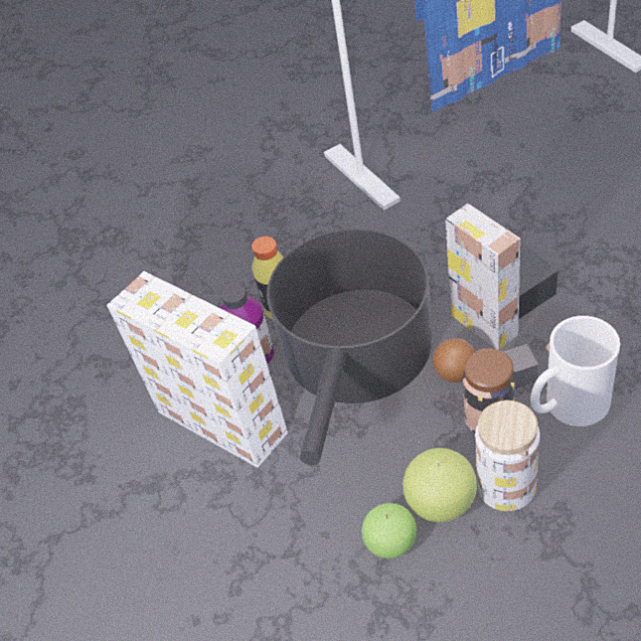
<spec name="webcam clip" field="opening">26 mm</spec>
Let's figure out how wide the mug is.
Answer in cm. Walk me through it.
Depth ~ 112.9 cm
Edges: (550, 360), (614, 382)
Apparent size = sqrt((614 - 550)**2 + (382 - 360)**2) = 68 px
Focal length ~ 970 px
Actual size = depth * apparent size / focal length = 112.9 * 68 / 970 = 7.9 cm
